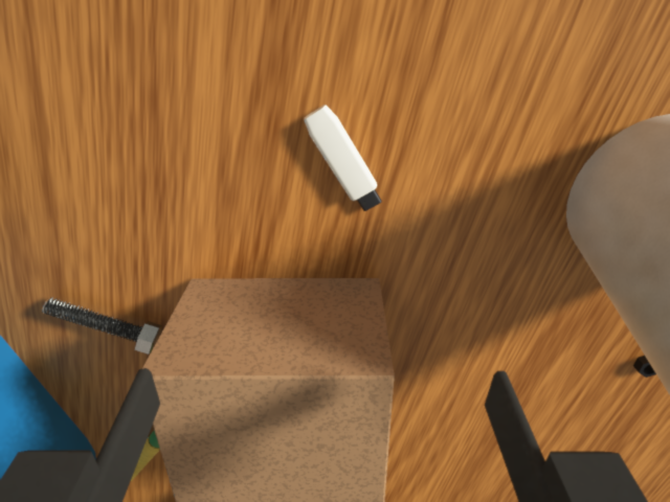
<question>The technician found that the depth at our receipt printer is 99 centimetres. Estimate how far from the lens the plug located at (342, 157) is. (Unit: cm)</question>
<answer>16 centimetres</answer>
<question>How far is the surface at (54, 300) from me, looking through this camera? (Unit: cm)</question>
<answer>19 centimetres</answer>
